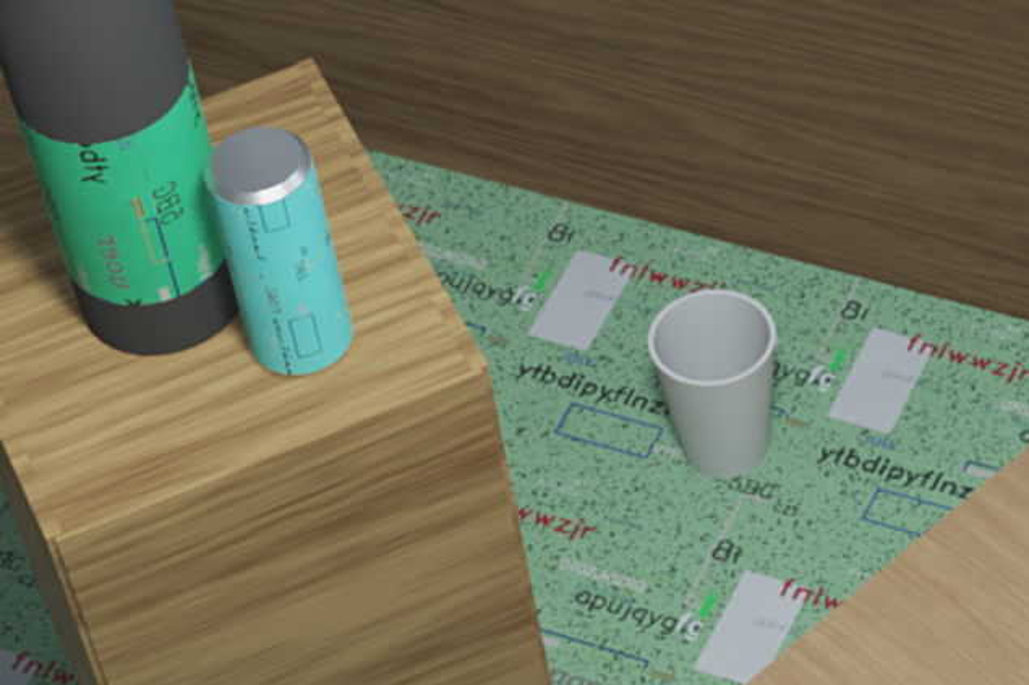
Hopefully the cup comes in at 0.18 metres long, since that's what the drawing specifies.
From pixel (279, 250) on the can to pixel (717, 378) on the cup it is 0.57 metres.
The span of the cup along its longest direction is 0.12 metres.
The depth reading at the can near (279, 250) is 1.79 metres.
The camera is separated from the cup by 2.32 metres.
